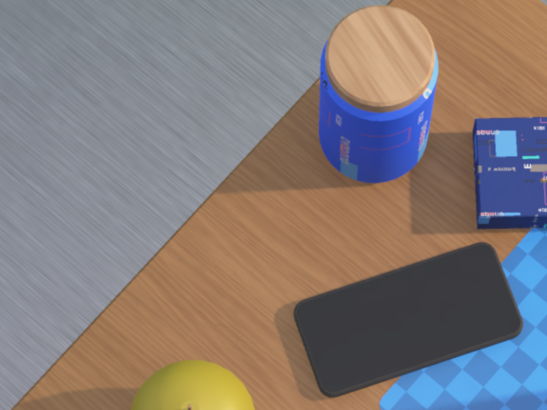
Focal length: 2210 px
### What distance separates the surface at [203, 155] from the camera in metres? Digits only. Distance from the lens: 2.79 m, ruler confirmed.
2.79

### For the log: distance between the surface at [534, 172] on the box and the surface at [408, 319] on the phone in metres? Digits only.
0.15

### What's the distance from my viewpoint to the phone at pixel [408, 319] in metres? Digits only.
1.68

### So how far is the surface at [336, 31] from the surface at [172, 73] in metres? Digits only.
1.26

